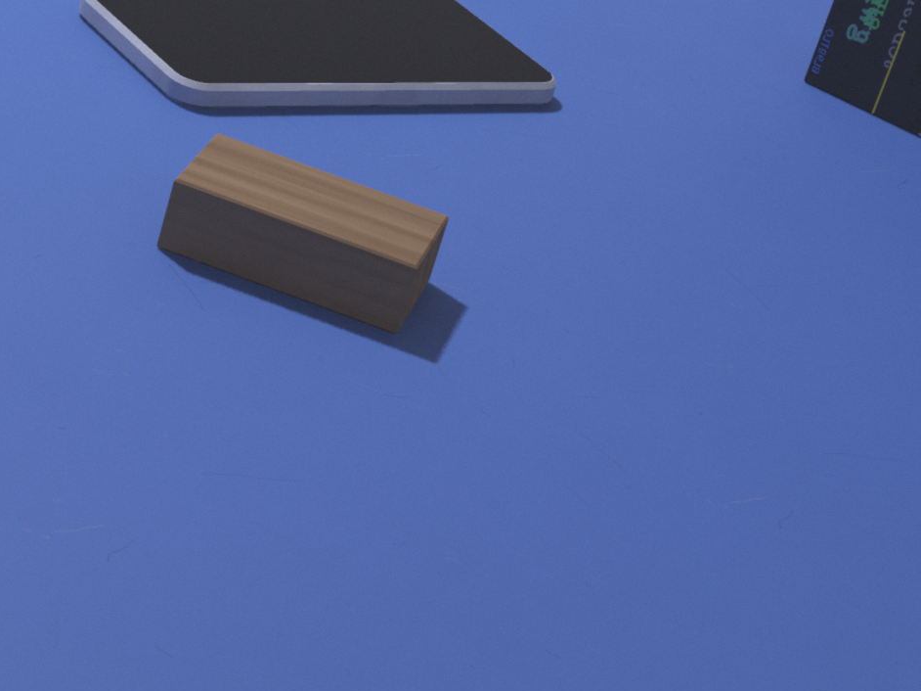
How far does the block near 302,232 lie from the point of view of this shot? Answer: 28.6 in
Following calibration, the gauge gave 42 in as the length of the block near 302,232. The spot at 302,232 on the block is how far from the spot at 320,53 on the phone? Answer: 6.2 in
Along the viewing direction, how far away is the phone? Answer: 34.3 in
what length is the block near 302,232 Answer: 42 in can't be right. It looks like about 2.9 in.
